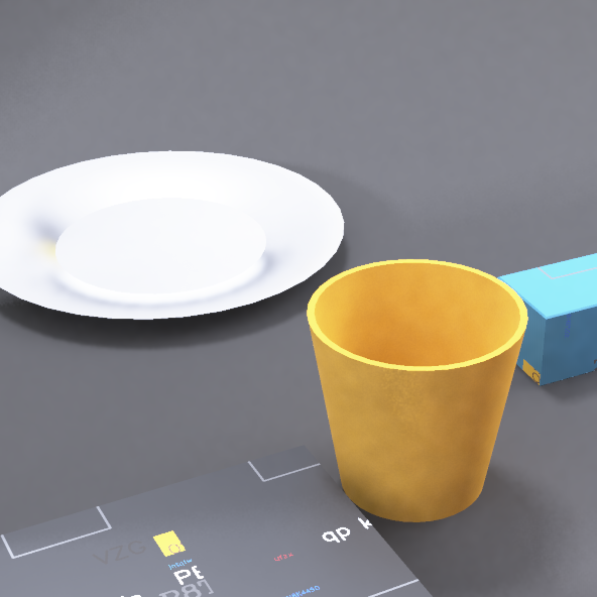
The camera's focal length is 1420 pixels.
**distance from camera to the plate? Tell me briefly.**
Roughly 80.2 centimeters.

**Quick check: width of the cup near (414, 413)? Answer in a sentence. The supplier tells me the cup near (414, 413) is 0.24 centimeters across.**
Roughly 7.9 centimeters. The 0.24 centimeters figure must have the wrong number or unit.

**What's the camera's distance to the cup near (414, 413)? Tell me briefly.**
Maybe 55.5 centimeters.

